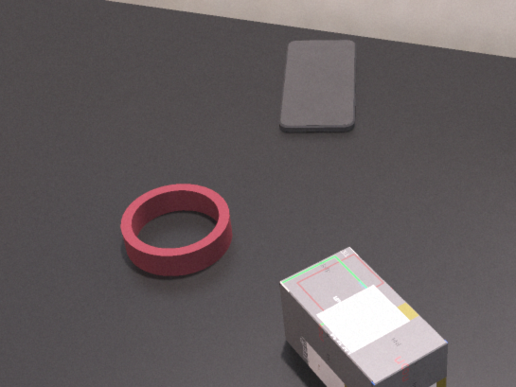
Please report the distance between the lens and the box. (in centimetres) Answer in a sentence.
The box sits about 77.6 centimeters away.
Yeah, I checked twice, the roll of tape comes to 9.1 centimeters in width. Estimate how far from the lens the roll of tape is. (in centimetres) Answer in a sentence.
It's 90.3 centimeters away.
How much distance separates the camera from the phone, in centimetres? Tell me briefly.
Depth: 110.7 centimeters.
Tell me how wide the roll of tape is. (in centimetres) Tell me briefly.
9.1 centimeters wide.
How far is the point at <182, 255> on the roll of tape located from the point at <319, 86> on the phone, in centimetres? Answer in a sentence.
I get 28.3 centimeters.
